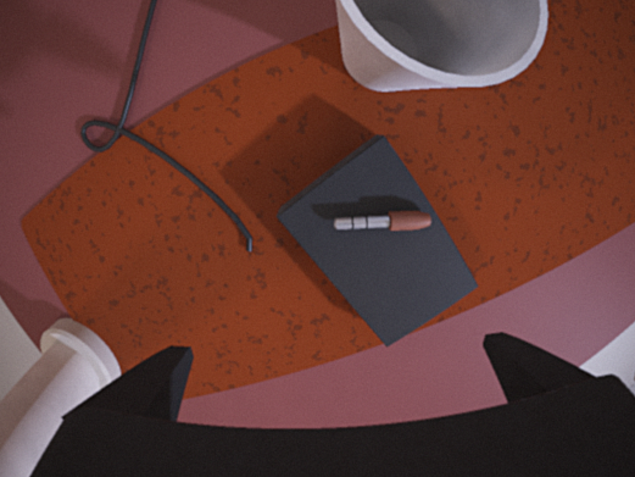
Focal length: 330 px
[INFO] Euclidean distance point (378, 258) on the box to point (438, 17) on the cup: 13.5 centimeters
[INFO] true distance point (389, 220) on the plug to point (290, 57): 11 centimeters
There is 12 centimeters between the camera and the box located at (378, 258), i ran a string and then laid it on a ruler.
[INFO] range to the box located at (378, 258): 12 centimeters
